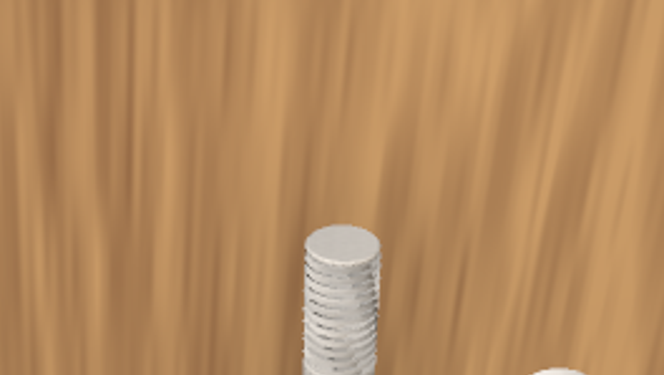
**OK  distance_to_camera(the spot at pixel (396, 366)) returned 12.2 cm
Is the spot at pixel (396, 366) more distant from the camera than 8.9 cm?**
yes

